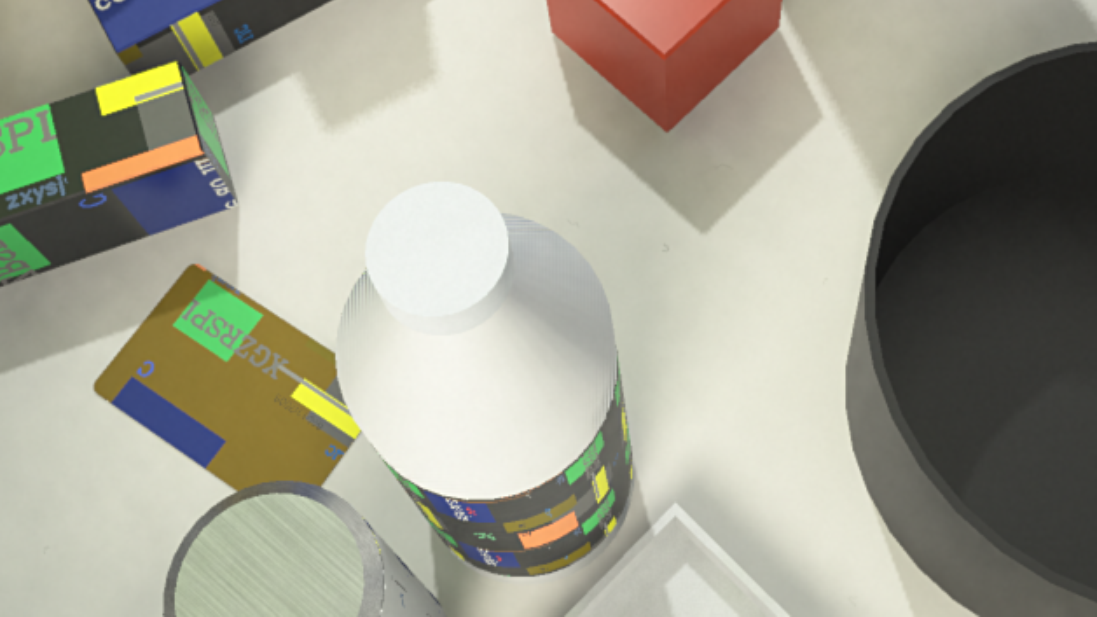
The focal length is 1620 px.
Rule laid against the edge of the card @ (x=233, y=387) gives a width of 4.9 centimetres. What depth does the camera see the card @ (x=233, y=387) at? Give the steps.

True size = 4.9 cm (given)
Edges: (191, 459), (286, 321)
Apparent size = √((286 - 191)² + (459 - 321)²) = 168 px
Depth = focal length · true size / apparent size = 1620 · 4.9 / 168 = 47.3 cm
